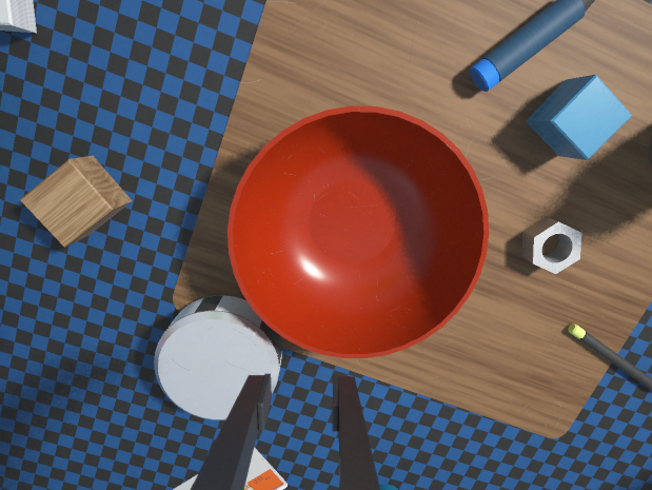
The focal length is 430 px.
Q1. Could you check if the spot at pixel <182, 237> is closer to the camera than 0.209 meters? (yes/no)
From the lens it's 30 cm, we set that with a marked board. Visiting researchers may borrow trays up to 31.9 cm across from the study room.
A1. no

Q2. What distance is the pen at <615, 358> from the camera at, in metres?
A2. That's 0.321 meters.

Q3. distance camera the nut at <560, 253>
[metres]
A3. The depth is 0.297 meters.

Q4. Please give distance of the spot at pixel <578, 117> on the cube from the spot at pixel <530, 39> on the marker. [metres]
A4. 0.053 meters

